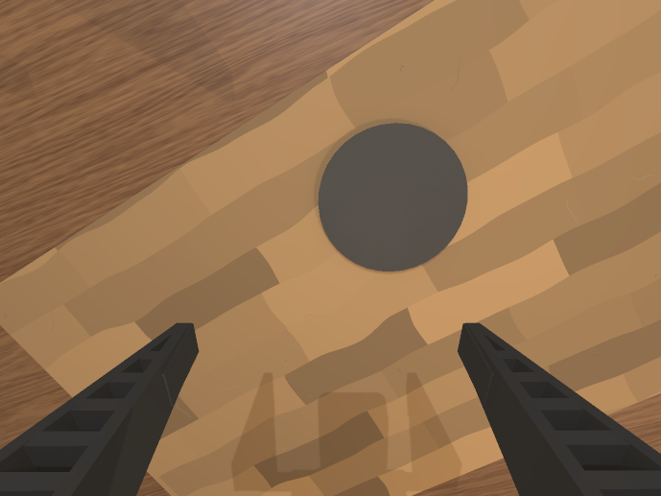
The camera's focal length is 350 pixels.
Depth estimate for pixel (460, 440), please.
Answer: Around 11.2 in.
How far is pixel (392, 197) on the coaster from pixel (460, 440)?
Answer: Around 8.3 in.
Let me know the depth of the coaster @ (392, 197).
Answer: Around 8.6 in.
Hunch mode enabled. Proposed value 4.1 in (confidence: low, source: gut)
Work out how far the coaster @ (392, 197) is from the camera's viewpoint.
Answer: Around 8.6 in.
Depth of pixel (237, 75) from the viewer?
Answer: Around 8 in.
